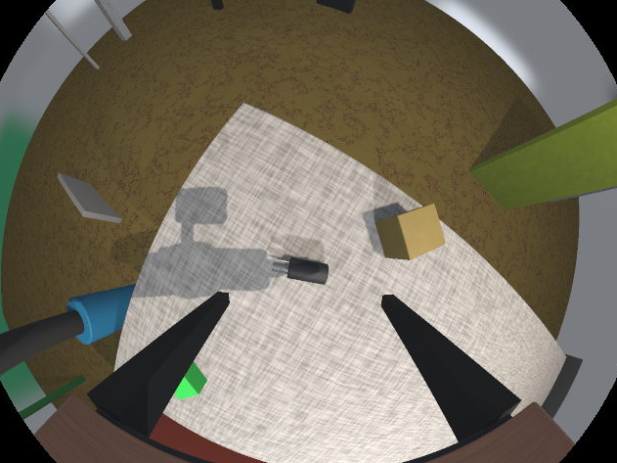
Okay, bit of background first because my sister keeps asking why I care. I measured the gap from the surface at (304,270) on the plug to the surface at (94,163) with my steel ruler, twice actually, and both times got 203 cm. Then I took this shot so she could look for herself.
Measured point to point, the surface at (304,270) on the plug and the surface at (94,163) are 203 cm apart.
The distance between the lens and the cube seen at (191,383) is 19 cm.
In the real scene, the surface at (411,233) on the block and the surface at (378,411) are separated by 29 cm, point to point.
